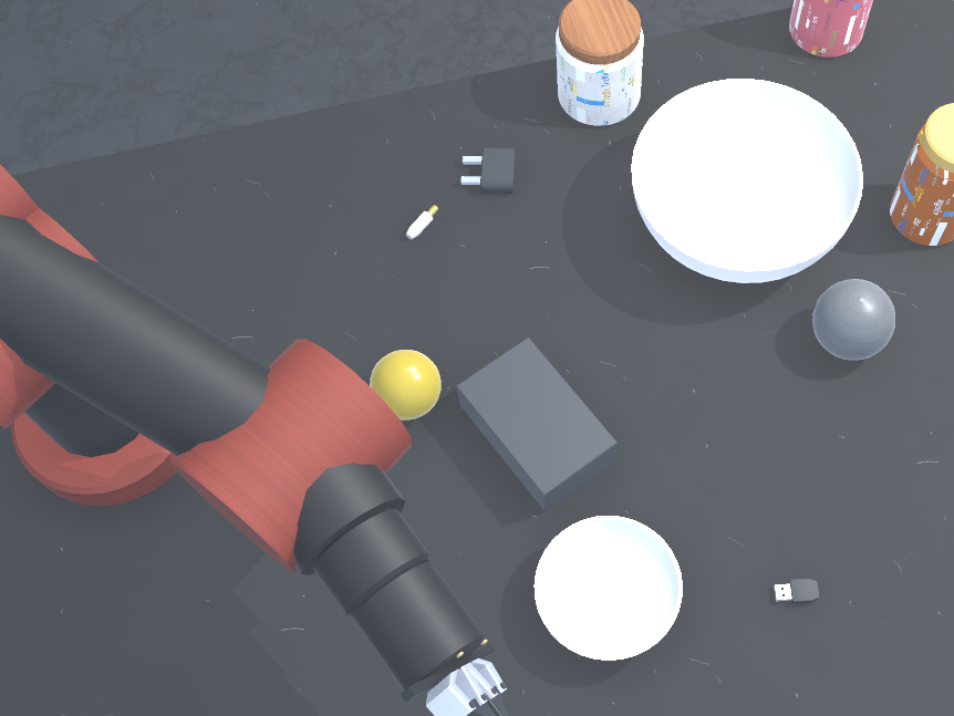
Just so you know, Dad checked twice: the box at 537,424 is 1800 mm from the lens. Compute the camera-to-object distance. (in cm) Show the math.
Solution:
Depth = 180.0 cm, as given
So the depth is 180.0 cm.
